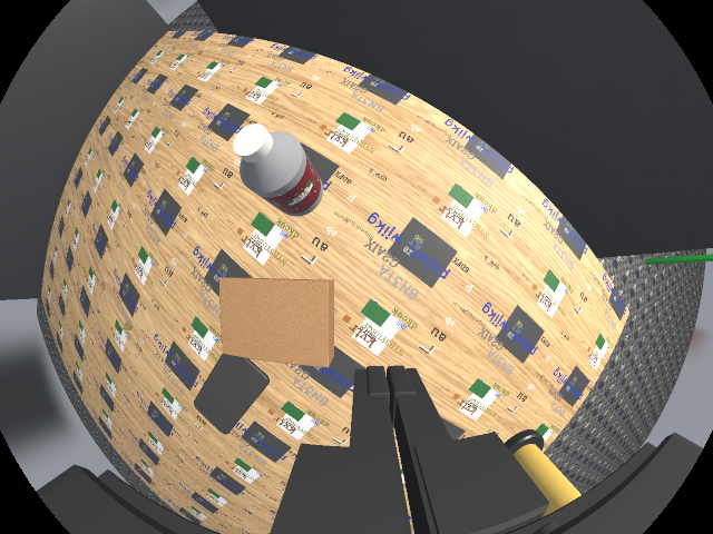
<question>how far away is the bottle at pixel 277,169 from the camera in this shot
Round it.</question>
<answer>19 centimeters.</answer>
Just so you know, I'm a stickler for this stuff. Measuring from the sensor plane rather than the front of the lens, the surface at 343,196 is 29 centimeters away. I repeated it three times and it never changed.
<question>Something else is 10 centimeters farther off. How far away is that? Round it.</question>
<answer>39 centimeters.</answer>
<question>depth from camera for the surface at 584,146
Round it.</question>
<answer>25 centimeters.</answer>
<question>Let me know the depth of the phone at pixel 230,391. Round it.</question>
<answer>29 centimeters.</answer>
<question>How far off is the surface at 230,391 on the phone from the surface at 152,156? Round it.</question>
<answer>45 centimeters.</answer>
